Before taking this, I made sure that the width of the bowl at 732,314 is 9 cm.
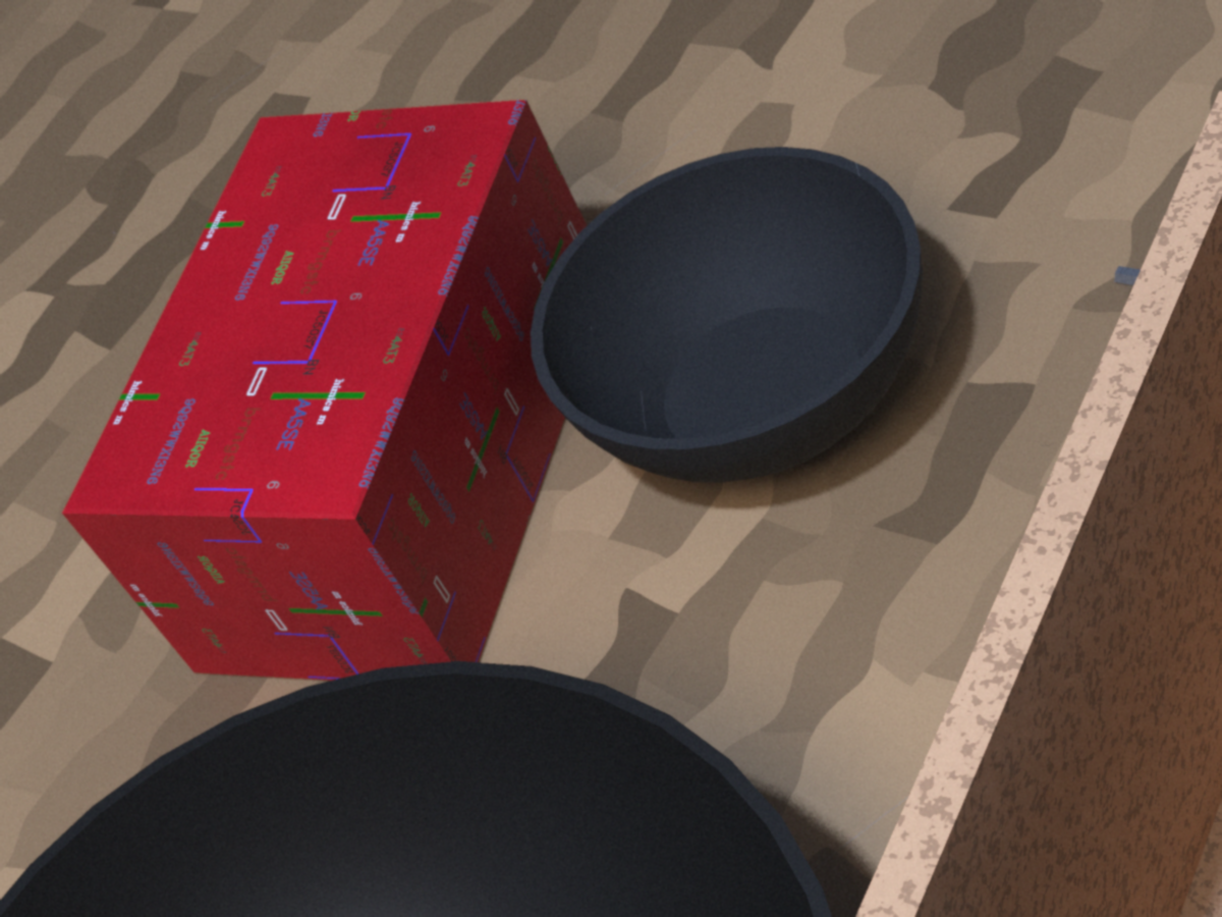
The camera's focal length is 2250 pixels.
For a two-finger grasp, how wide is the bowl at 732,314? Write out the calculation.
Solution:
Actual size = 9.0 cm (given)
No estimate is needed, so the answer is 9.0 cm.
